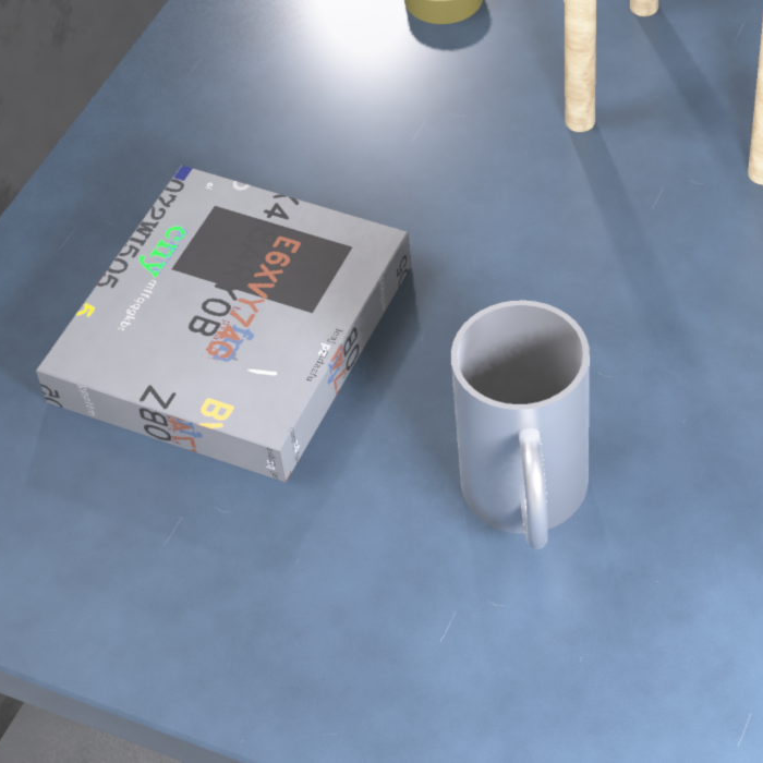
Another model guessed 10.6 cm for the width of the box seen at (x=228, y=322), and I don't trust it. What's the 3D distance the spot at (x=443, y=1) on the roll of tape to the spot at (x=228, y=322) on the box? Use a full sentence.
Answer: A straight line from the spot at (x=443, y=1) on the roll of tape to the spot at (x=228, y=322) on the box would be 28.2 cm long.
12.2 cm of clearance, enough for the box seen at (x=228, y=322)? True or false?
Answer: False.
